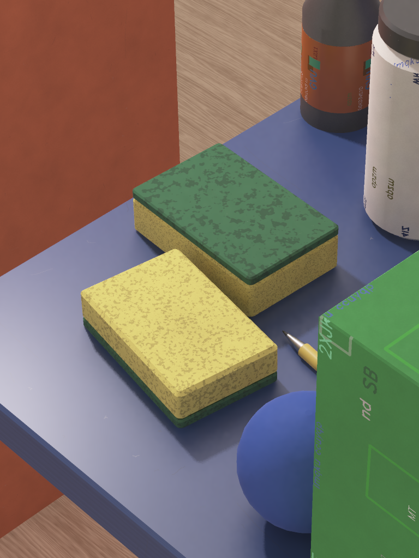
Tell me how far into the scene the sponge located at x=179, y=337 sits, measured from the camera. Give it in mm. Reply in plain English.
Depth: 894 mm.
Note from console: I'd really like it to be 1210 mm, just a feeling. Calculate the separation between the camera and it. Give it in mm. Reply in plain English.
Roughly 894 mm from the viewpoint.
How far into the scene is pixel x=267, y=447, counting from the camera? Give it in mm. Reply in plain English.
793 mm.
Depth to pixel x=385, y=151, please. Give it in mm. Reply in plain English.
Looks like 948 mm.
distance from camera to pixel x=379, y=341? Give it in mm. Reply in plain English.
Roughly 646 mm from the viewpoint.
